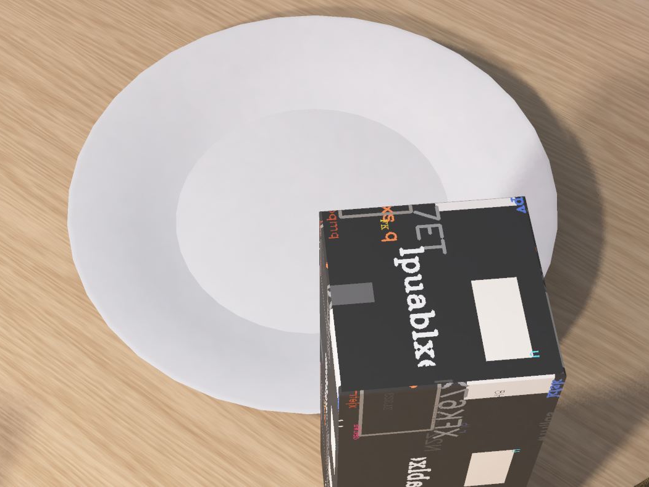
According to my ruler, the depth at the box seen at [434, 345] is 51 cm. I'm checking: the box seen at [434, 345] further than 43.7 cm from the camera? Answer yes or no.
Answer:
yes
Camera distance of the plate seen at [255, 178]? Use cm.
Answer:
89.8 cm
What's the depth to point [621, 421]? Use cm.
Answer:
79.1 cm
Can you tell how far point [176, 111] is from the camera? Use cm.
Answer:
91.8 cm
